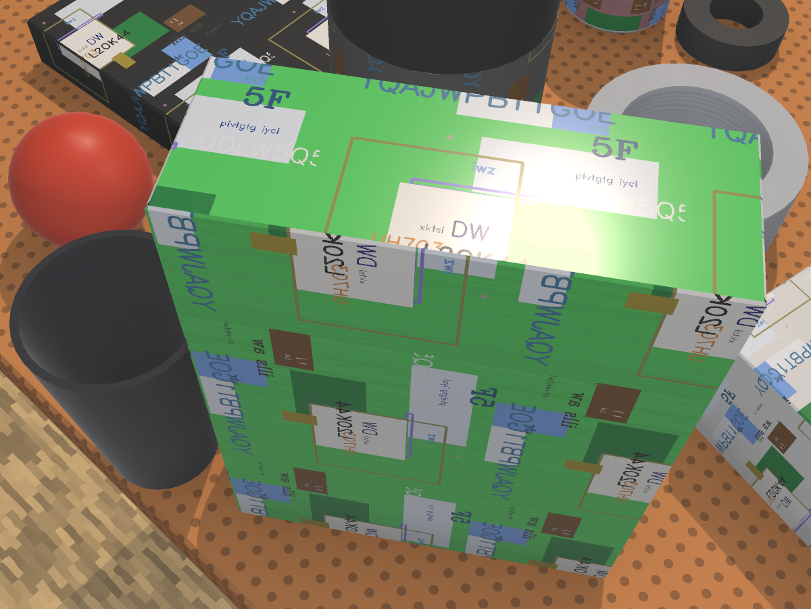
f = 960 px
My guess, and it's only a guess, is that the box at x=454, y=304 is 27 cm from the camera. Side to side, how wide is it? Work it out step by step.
Distance from the camera ≈ 26.1 cm
Opposite edges: (167, 283), (733, 363)
Size in the image = √((733 - 167)² + (363 - 283)²) = 572 px
True size = distance from the camera · size in the image / focal length = 26.1 · 572 / 960 = 15.6 cm
